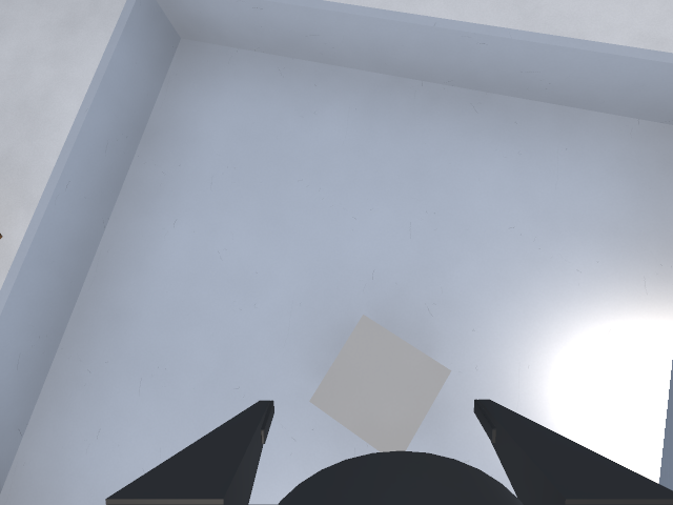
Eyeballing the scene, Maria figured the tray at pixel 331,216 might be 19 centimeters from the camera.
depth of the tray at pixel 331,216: 17 centimeters
